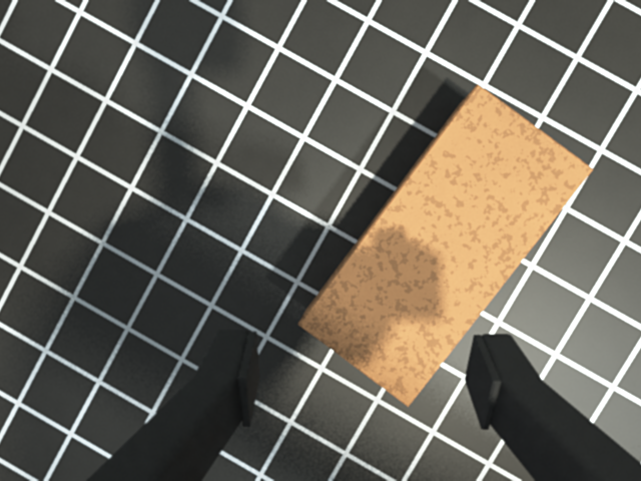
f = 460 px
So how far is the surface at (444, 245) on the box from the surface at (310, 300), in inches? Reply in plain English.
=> Taking depth into account, the surface at (444, 245) on the box and the surface at (310, 300) are 3.1 inches apart.
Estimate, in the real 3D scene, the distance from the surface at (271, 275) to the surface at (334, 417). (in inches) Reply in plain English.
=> A straight line from the surface at (271, 275) to the surface at (334, 417) would be 3.2 inches long.
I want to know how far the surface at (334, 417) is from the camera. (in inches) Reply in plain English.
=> Relative to the camera, the surface at (334, 417) sits at a depth of 9.5 inches.
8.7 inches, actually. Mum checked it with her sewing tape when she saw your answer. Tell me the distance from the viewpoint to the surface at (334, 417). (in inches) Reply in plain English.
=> Relative to the camera, the surface at (334, 417) sits at a depth of 8.7 inches.
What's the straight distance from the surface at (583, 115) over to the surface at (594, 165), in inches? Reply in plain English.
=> Straight-line distance, the surface at (583, 115) to the surface at (594, 165): 0.9 inches.
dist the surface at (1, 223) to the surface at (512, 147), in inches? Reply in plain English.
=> The straight-line distance between the surface at (1, 223) and the surface at (512, 147) is 9.3 inches.
